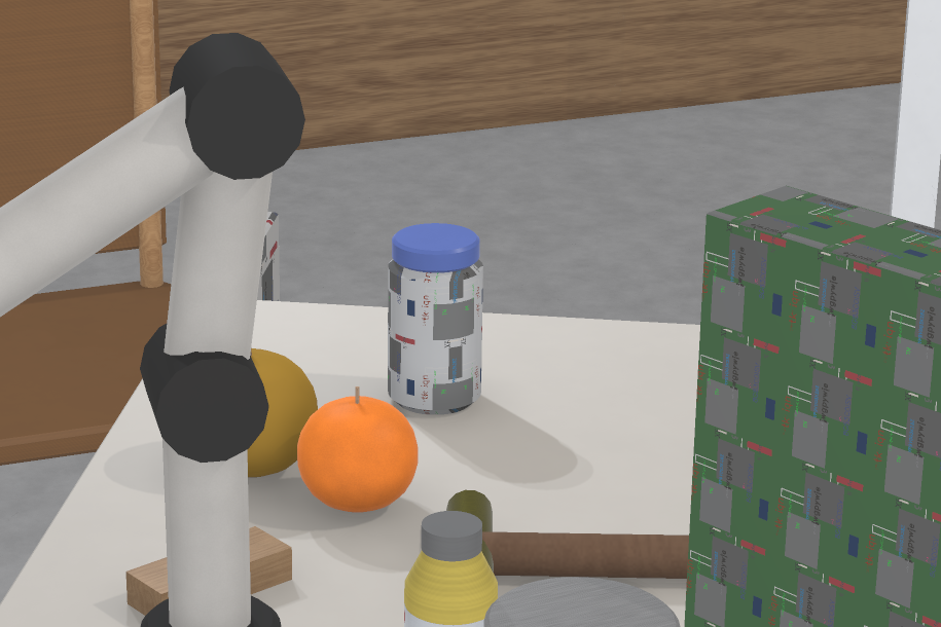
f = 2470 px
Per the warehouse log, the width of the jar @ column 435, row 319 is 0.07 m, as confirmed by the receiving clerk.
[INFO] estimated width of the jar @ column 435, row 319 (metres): 0.07
